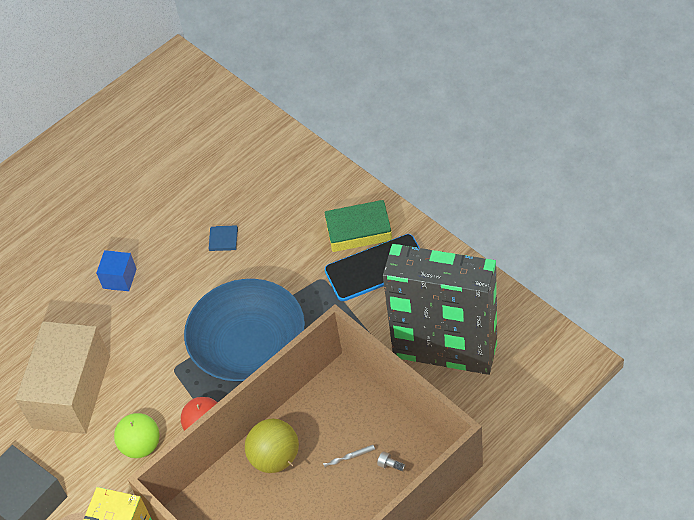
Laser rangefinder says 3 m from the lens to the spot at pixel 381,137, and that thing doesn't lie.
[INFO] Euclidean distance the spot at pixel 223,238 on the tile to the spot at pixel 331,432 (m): 0.36
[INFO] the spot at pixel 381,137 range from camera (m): 3
